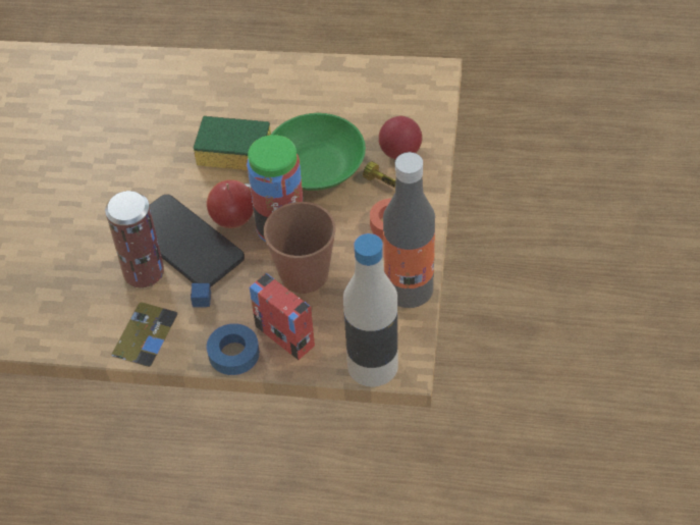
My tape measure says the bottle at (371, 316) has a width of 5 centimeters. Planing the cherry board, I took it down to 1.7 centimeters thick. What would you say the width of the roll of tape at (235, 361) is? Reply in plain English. The roll of tape at (235, 361) has a width of 5 centimeters.
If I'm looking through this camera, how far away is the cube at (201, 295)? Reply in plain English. The cube at (201, 295) is at a depth of 147 centimeters.
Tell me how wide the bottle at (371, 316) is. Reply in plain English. Measured across, the bottle at (371, 316) comes to 5 centimeters.
